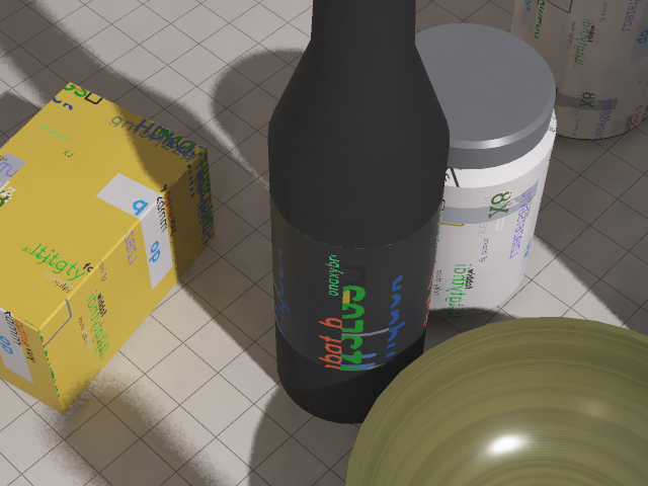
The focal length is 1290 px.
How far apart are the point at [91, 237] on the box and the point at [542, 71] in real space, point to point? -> It's about 0.182 meters.
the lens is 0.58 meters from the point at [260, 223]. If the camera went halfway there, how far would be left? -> Going by the figure you gave, it's 0.29 meters.
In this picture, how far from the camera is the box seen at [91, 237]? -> Depth: 0.497 meters.
